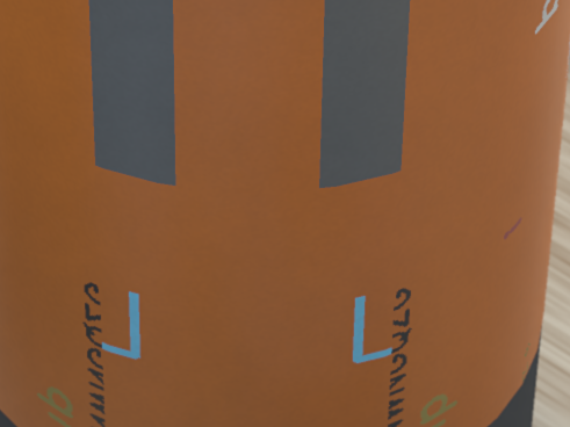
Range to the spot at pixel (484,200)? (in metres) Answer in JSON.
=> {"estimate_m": 0.416}
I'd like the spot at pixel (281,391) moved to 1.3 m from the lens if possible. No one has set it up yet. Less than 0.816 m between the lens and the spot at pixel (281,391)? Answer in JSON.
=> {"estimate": true}
